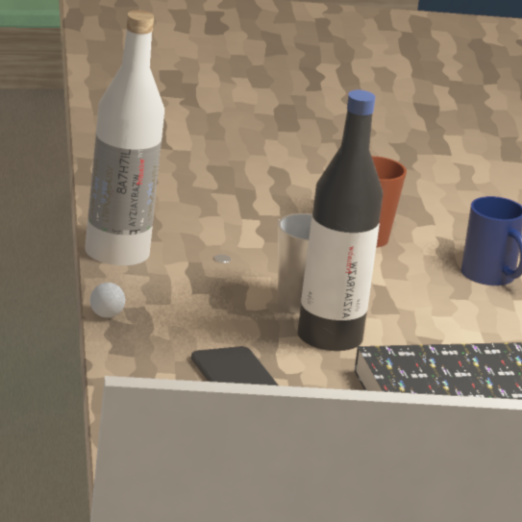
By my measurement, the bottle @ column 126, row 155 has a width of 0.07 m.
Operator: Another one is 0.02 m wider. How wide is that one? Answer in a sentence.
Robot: That comes to 0.09 m.
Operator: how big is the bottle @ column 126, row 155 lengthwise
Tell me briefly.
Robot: 0.29 m.
